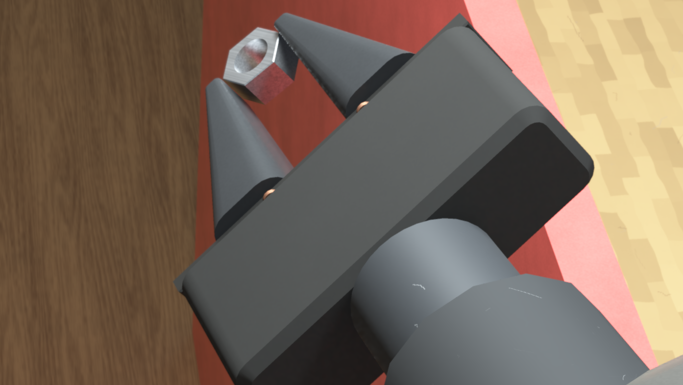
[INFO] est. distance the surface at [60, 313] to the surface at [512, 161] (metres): 1.48
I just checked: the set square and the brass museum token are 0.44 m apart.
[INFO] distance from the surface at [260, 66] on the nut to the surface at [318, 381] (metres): 0.12
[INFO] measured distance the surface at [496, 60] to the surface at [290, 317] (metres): 0.08
